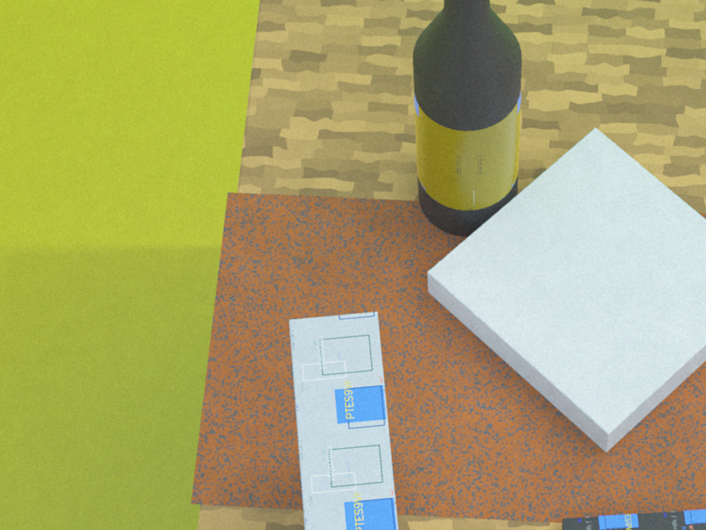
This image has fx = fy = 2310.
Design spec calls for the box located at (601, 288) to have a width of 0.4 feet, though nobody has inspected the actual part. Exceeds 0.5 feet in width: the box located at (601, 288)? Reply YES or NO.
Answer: YES
